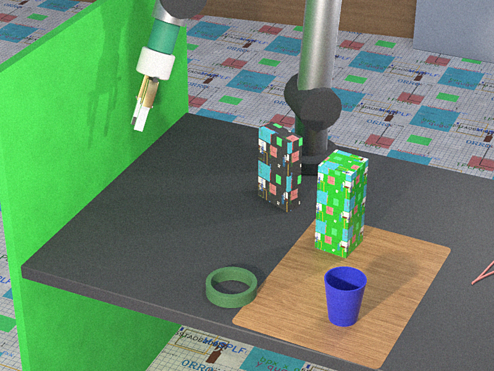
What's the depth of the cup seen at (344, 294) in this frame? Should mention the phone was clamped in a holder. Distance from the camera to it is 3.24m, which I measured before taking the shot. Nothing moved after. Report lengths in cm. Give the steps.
Depth = 324.0 cm (given)
So the depth is 324.0 cm.
